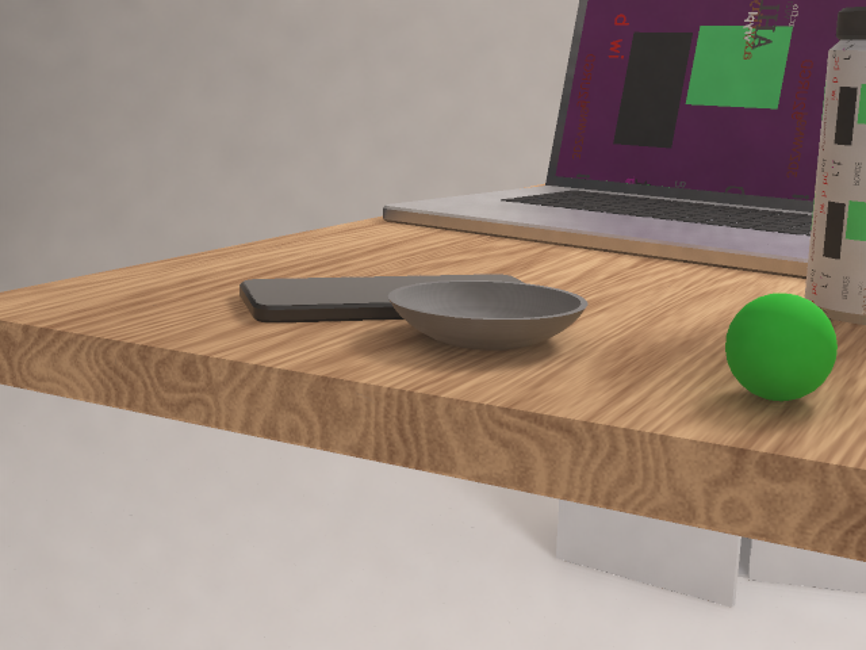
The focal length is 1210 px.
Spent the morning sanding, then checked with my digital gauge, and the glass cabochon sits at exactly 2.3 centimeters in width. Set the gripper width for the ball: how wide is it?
Just about 3.9 centimeters.
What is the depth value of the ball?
42.7 centimeters, roughly.
